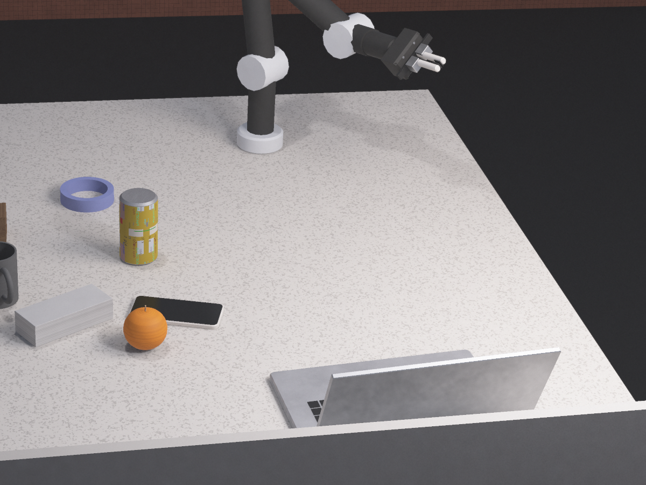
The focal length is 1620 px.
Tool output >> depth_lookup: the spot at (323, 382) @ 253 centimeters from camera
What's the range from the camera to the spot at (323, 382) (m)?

2.53 m

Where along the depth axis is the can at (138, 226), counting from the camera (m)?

2.8 m

